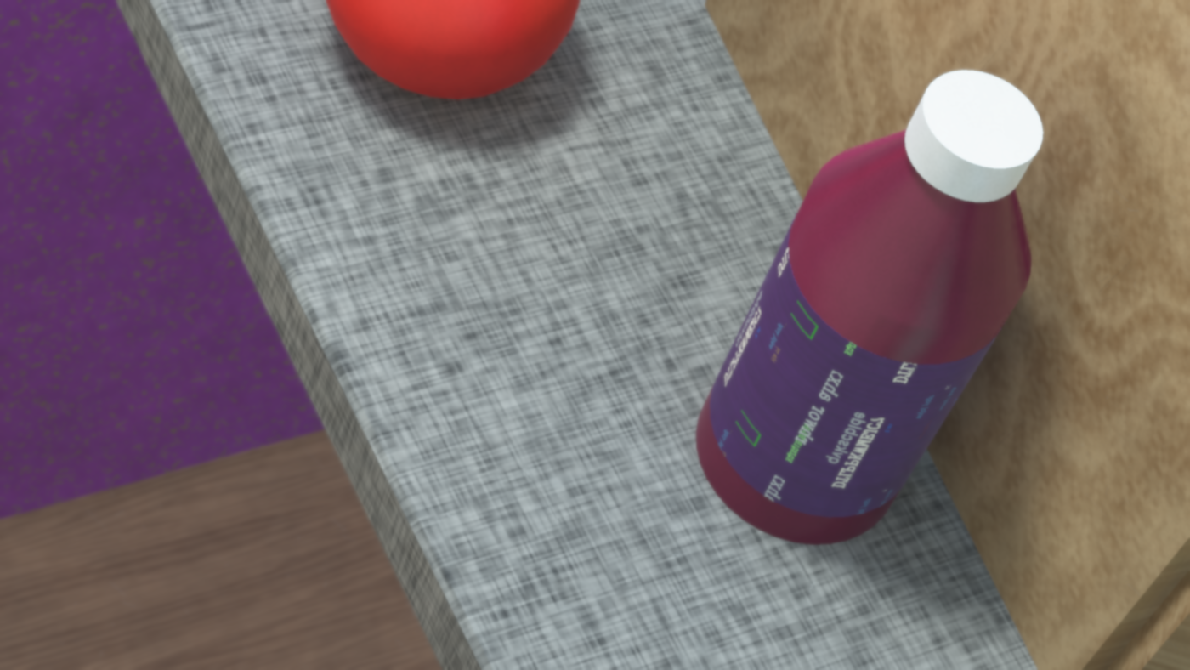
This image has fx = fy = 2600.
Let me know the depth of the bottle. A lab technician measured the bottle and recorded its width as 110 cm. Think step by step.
110 cm can't be right, so I'll go by the picture.
Real size ≈ 5.9 cm
Endpoints: (781, 244), (979, 365)
Size in the image = √((979 − 781)² + (365 − 244)²) = 232 px
Distance = focal length × real size ÷ size in the image = 2600 × 5.9 ÷ 232 = 66.1 cm
